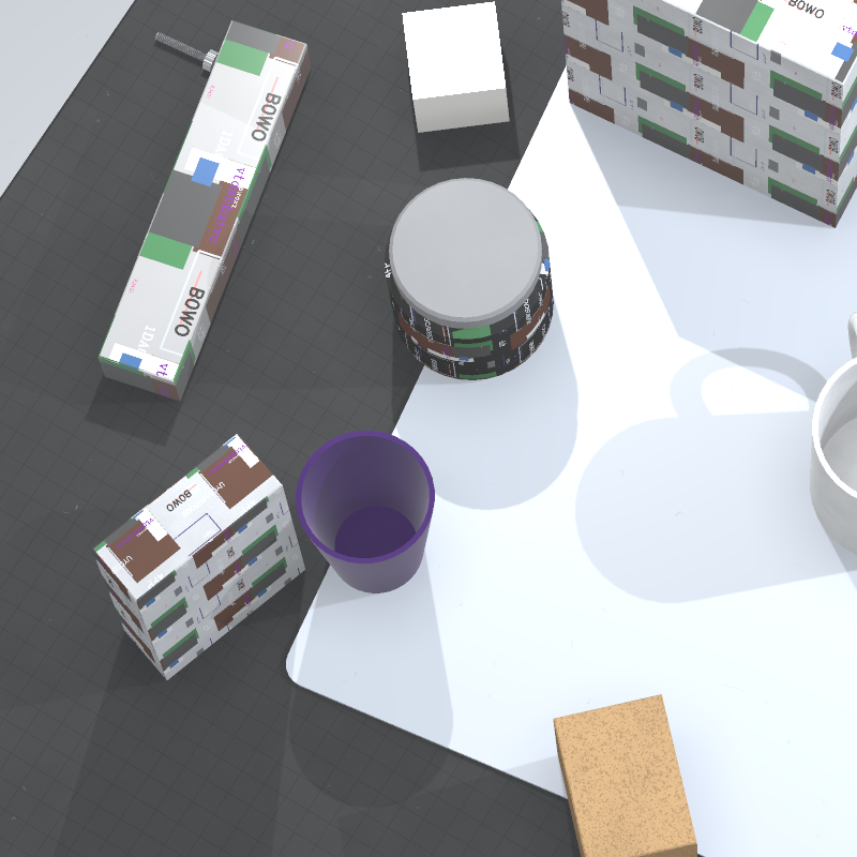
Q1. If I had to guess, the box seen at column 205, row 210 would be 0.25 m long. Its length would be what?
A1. 0.22 m

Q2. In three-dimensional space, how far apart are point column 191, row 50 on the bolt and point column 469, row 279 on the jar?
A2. 0.25 m

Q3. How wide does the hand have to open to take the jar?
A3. 0.09 m

